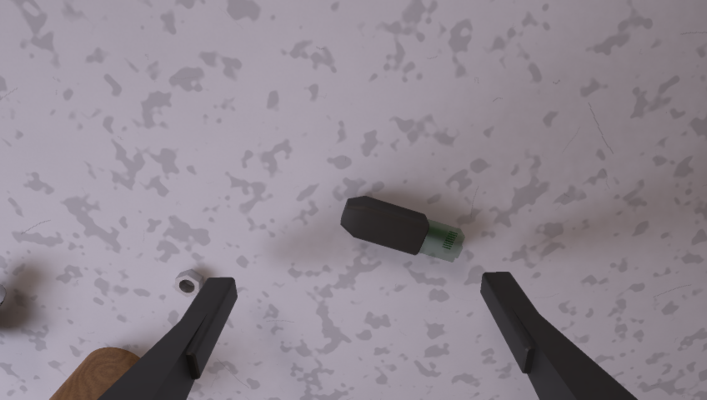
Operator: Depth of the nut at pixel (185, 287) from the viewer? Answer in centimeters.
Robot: The nut at pixel (185, 287) sits about 15.7 cm away.
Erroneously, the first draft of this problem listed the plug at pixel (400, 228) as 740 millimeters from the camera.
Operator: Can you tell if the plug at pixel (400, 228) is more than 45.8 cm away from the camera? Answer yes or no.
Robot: No.
